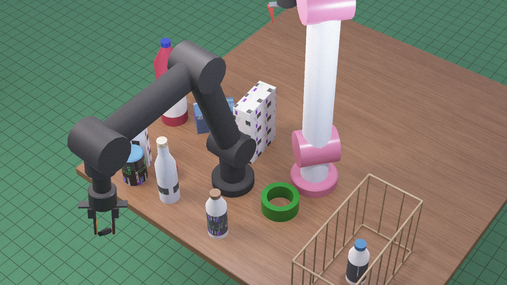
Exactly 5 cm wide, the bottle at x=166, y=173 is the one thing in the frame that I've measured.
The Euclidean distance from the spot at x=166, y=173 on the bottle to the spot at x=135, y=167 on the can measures 11 cm.
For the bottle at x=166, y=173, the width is 5 cm.
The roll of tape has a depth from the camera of 171 cm.
